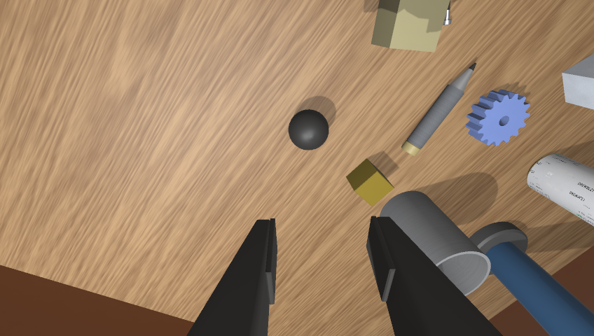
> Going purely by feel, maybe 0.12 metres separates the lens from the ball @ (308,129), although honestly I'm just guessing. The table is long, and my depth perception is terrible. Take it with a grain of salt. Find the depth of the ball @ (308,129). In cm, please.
25.6
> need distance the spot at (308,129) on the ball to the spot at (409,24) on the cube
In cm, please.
11.7
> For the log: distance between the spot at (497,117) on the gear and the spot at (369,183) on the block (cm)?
15.3
